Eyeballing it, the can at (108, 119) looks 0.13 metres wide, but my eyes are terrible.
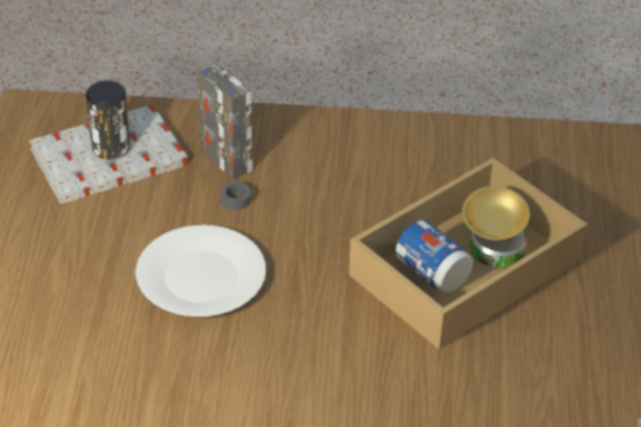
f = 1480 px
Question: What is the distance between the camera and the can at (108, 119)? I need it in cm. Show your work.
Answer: Physical size ≈ 6.2 cm
Edges: (89, 121), (127, 118)
Size in pixels = √((127 − 89)² + (121 − 118)²) = 38 px
Depth = focal length × physical size ÷ size in pixels = 1480 × 6.2 ÷ 38 = 241.5 cm
